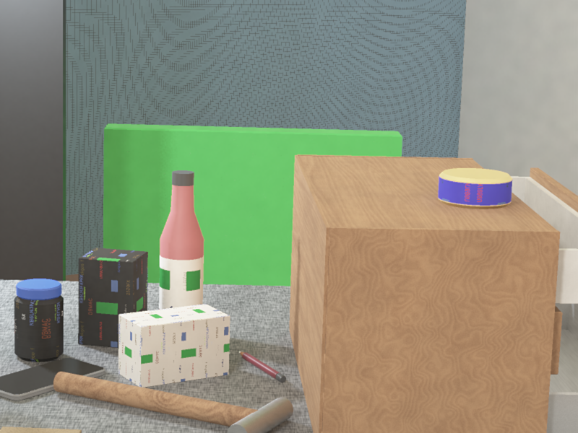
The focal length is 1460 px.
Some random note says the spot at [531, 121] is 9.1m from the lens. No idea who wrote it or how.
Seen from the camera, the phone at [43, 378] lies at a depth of 1.8m.
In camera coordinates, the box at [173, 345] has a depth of 1.8m.
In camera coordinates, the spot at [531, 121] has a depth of 5.3m.
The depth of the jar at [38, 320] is 1.9m.
